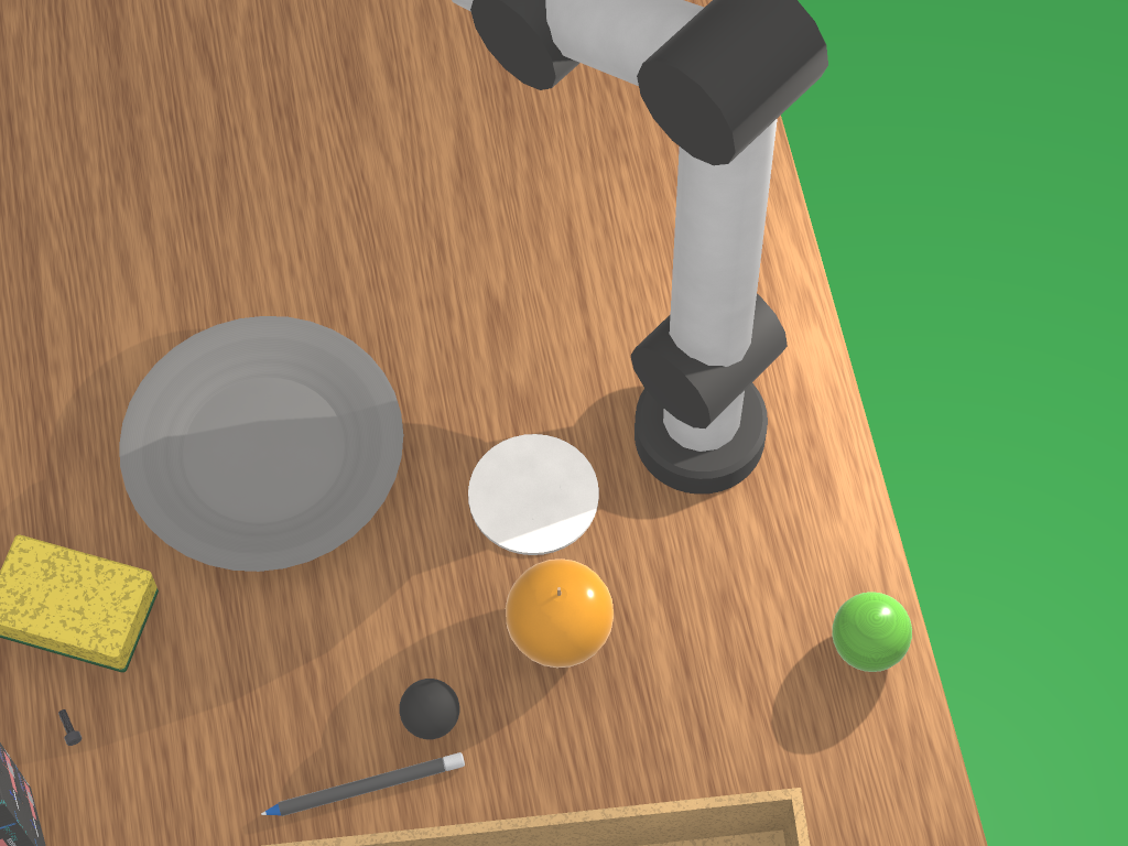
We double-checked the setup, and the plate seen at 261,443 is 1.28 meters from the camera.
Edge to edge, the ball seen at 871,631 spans 0.04 meters.
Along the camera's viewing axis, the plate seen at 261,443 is 1.28 meters out.
